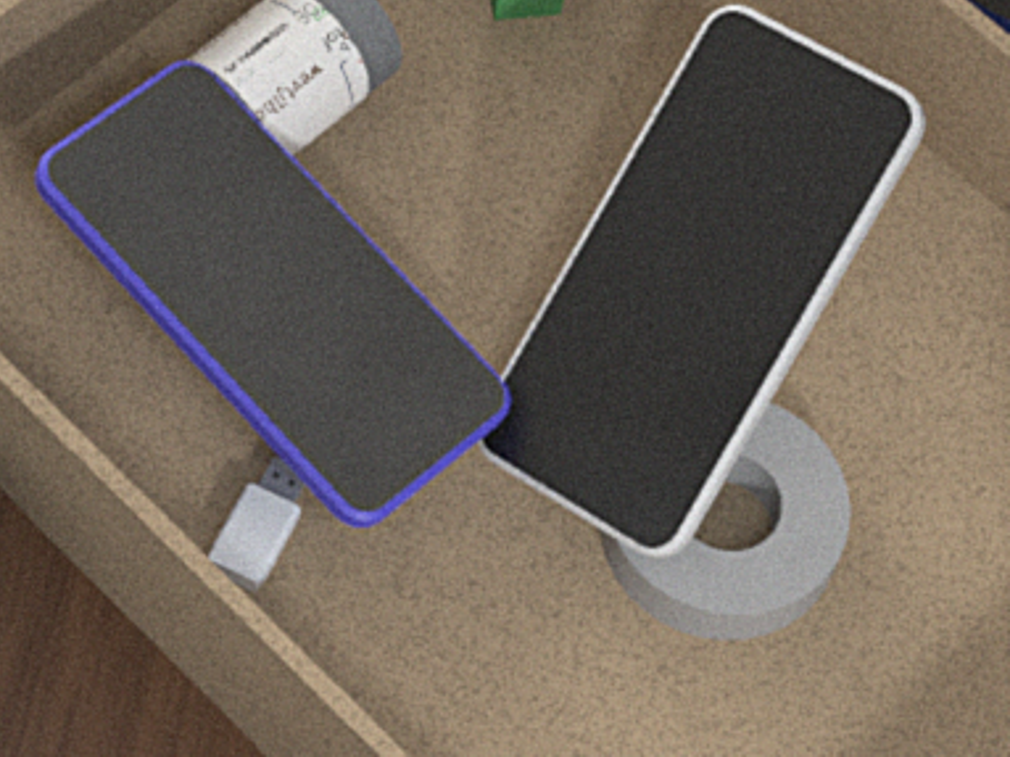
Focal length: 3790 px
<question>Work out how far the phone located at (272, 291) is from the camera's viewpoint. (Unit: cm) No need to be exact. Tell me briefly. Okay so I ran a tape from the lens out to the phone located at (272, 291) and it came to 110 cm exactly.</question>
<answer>That's 110 cm.</answer>
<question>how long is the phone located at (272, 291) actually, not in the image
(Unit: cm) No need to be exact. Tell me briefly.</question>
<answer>14 cm end to end.</answer>
